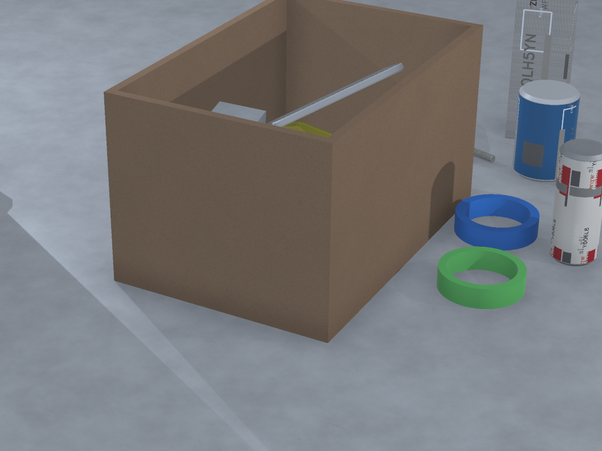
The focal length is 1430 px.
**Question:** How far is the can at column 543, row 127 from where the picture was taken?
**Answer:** 174 centimetres

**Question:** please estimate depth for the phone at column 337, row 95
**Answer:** 153 centimetres

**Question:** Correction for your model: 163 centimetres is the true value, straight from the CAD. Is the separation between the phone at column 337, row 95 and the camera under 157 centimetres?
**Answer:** no

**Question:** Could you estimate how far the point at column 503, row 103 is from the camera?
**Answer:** 213 centimetres

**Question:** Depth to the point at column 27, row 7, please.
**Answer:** 250 centimetres

